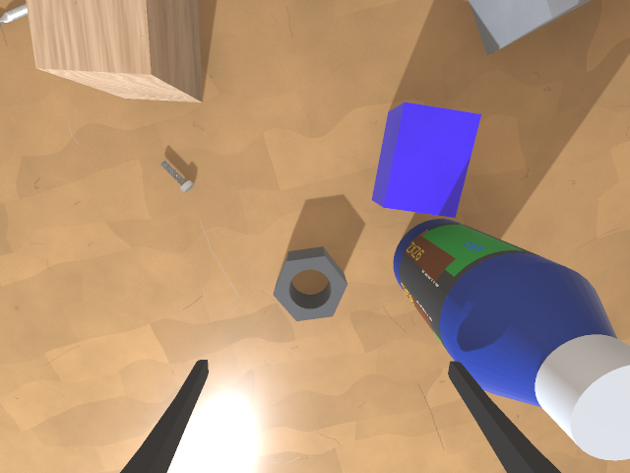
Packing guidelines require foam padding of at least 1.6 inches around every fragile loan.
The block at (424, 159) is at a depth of 6 inches.
